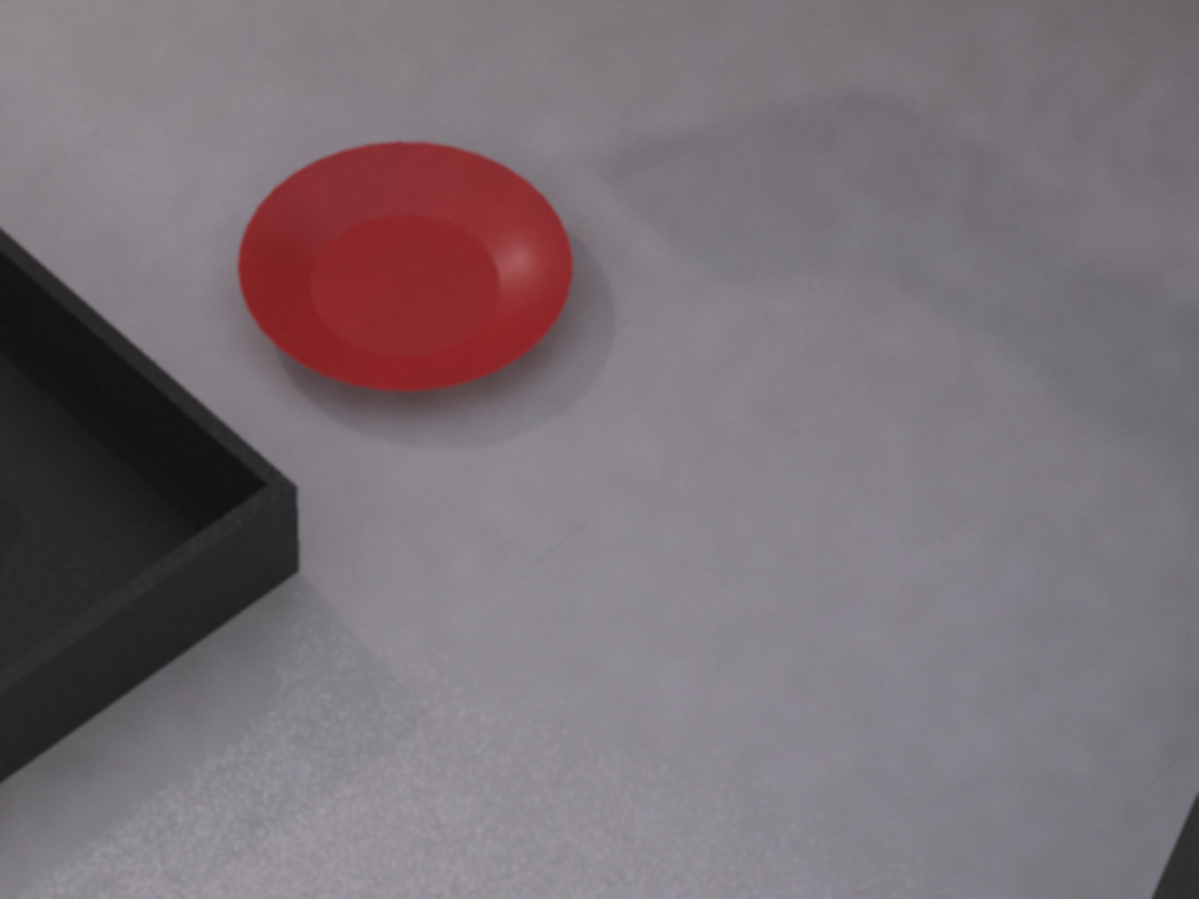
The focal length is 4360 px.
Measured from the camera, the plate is 8.5 feet away.
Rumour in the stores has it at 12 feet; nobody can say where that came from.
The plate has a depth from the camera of 8.5 feet.
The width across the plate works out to 0.6 feet.
